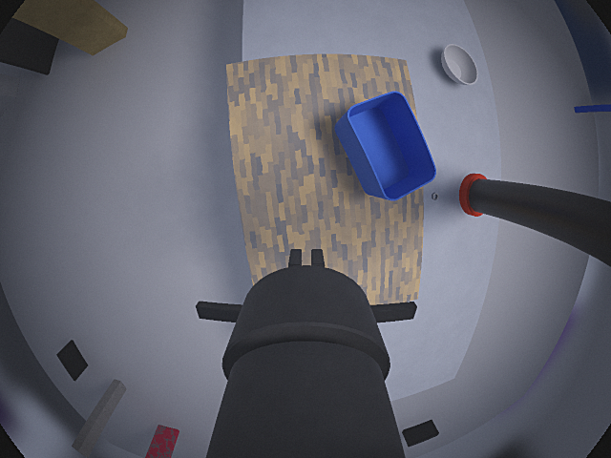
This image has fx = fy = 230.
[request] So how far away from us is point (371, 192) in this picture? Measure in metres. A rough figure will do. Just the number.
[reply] 0.33
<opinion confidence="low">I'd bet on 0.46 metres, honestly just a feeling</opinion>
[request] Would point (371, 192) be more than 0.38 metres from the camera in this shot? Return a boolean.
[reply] false
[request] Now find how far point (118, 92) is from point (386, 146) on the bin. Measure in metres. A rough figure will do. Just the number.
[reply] 1.39
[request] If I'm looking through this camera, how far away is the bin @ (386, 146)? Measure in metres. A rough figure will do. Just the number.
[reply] 0.35
